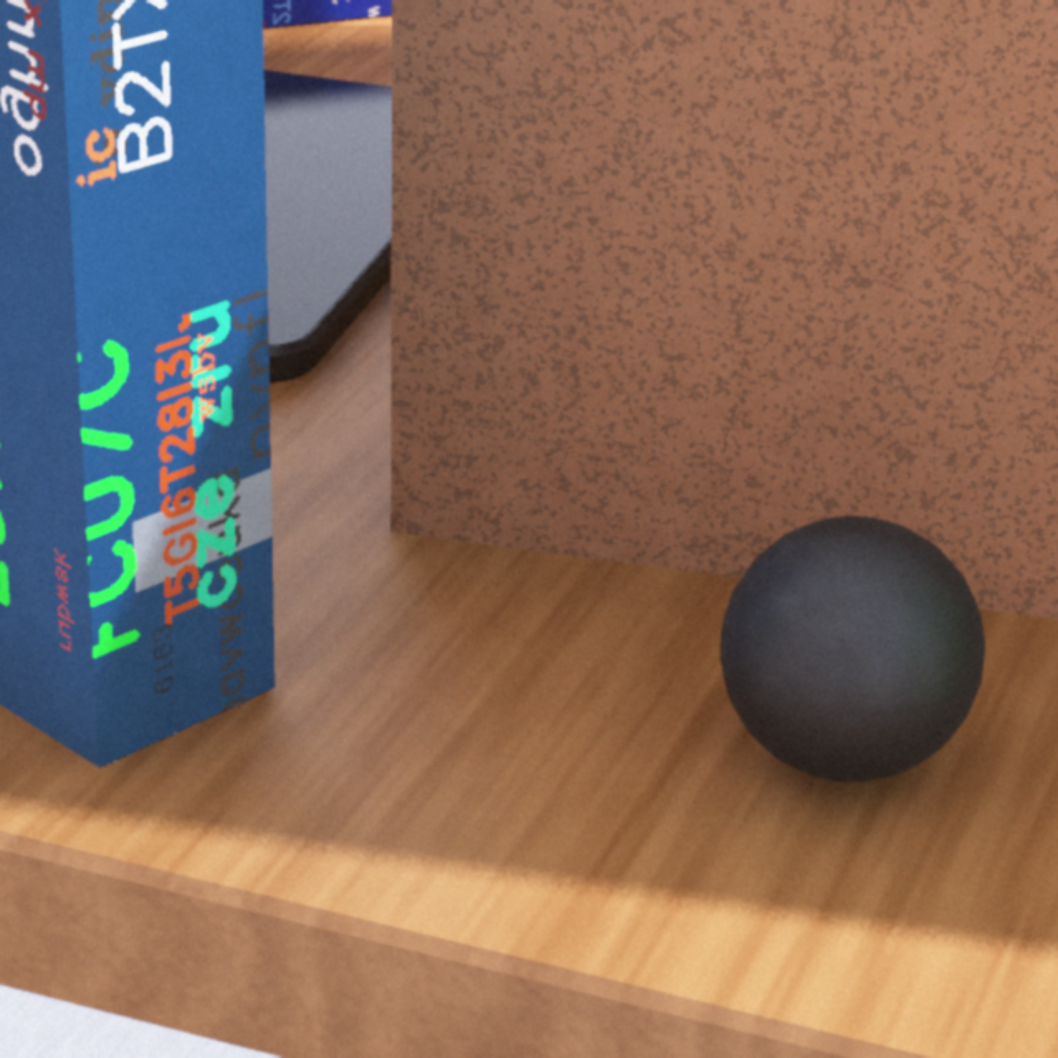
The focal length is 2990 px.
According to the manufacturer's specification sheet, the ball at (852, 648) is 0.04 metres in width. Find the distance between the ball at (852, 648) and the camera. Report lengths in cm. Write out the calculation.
Real size = 4.0 cm (from the question)
Endpoints: (721, 648), (984, 648)
Apparent size = 984 - 721 = 263 px
Distance from the camera = focal length · real size / apparent size = 2990 · 4.0 / 263 = 45.5 cm
